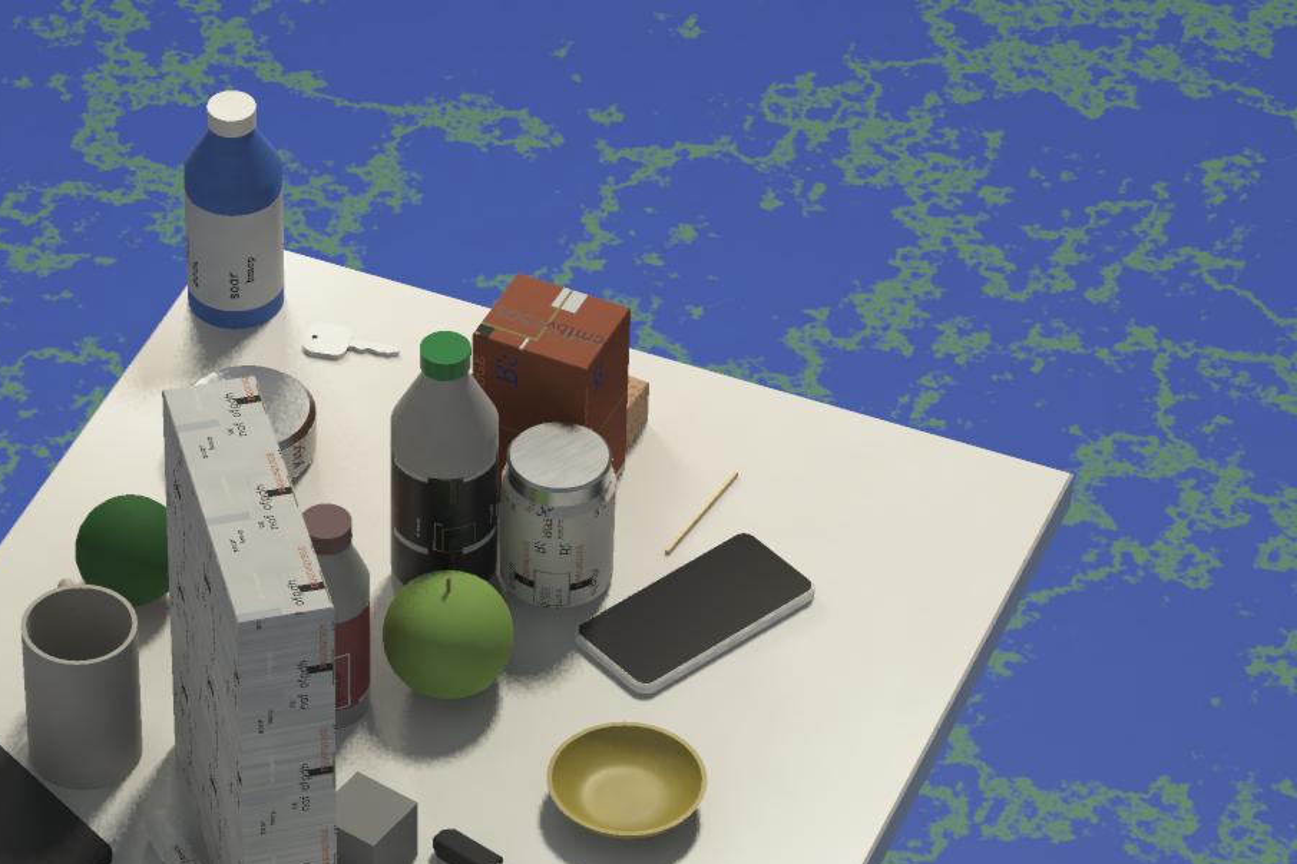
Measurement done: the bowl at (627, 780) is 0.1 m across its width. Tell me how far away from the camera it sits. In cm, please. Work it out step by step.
Actual size = 10.0 cm (from the question)
Edge pixels: (546, 780), (705, 780)
Apparent size = 705 - 546 = 159 px
Focal length ≈ 5870 px
Depth = focal length × actual size / apparent size = 5870 × 10.0 / 159 = 369.2 cm
